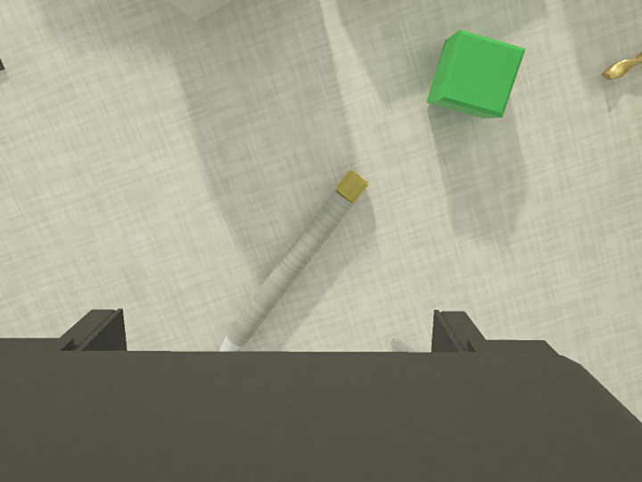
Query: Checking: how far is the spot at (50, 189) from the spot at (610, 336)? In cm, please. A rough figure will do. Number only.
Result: 27
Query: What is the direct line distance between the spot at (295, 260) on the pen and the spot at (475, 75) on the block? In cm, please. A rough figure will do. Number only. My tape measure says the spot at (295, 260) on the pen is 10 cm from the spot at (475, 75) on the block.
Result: 10
